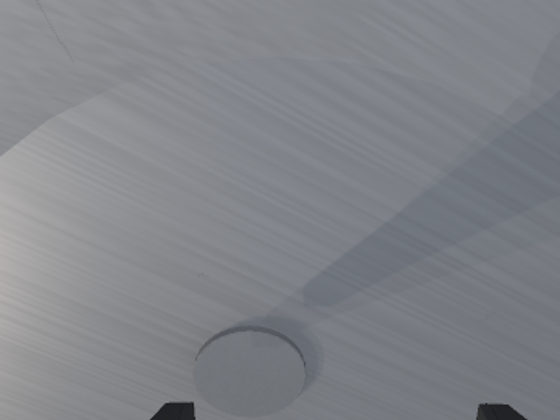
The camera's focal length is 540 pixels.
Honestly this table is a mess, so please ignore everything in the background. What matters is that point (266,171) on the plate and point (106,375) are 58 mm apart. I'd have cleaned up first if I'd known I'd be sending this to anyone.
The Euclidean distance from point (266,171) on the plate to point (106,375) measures 58 mm.
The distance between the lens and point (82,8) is 77 mm.
